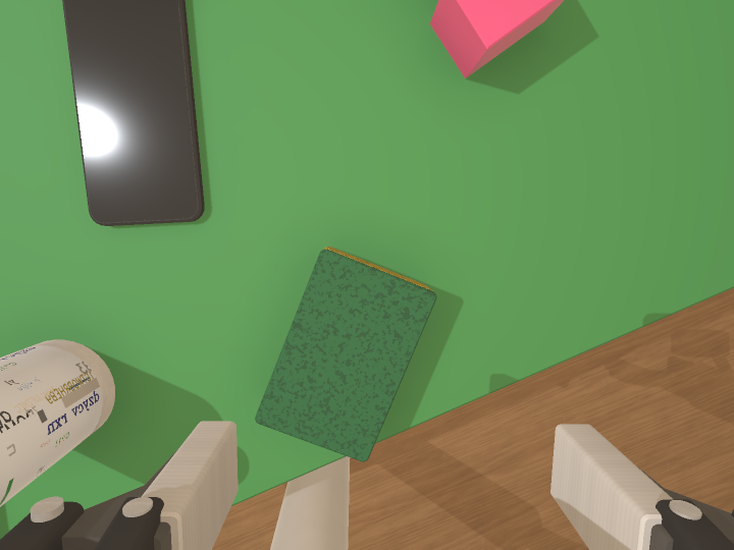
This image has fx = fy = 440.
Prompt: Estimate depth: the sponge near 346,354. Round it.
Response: 25 centimeters

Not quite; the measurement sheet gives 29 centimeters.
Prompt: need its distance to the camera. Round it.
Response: 29 centimeters

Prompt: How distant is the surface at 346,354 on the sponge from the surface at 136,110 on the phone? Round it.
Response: 22 centimeters

